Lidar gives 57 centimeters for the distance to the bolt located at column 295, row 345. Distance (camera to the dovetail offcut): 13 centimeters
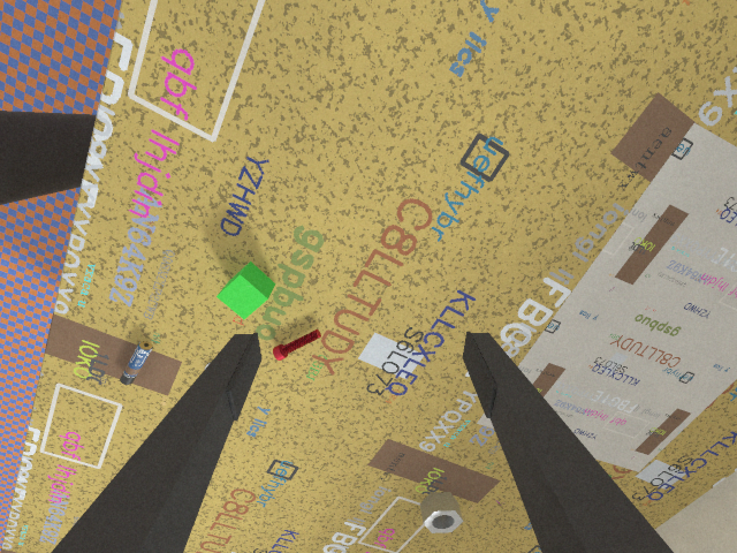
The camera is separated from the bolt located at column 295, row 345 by 57 centimeters.
